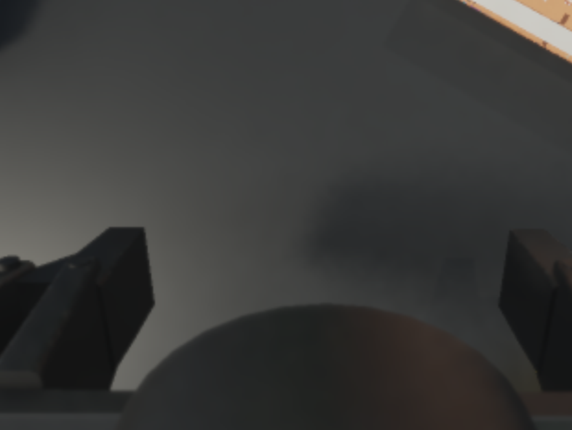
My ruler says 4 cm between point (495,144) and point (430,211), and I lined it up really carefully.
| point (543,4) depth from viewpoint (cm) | 21 |
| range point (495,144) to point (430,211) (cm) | 4 |
